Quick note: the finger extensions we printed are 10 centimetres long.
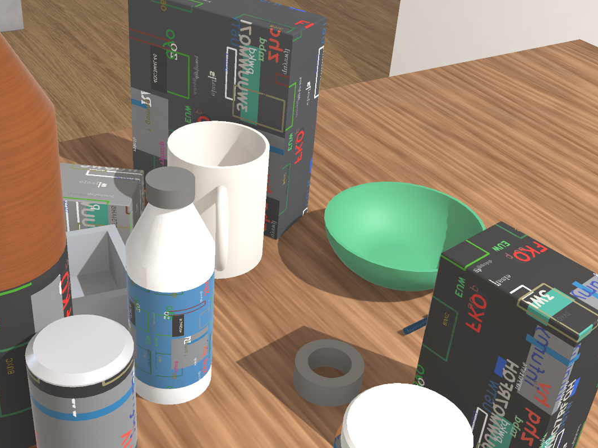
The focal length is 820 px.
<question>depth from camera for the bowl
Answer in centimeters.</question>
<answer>77 centimetres</answer>
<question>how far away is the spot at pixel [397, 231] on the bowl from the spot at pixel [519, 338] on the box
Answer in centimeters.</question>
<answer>30.4 centimetres</answer>
